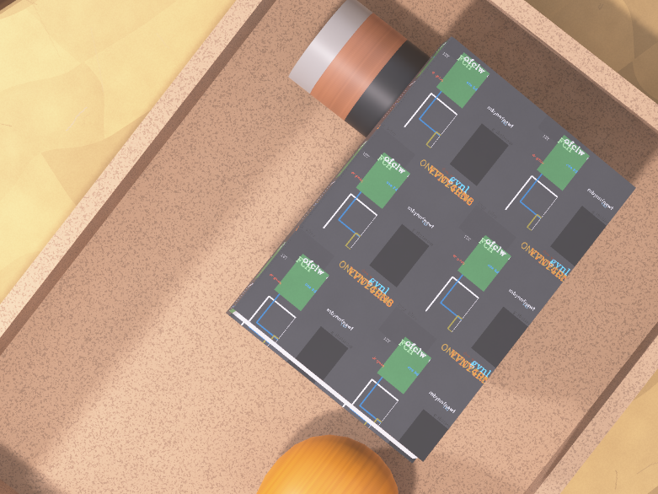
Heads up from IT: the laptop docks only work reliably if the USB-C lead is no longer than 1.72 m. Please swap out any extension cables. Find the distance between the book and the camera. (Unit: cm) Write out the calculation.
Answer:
Real size ≈ 12.9 cm
Edge pixels: (337, 174), (527, 326)
Apparent size = √((527 - 337)² + (326 - 174)²) = 243 px
Focal length ≈ 3360 px
Distance = focal length · real size / apparent size = 3360 · 12.9 / 243 = 178.4 cm
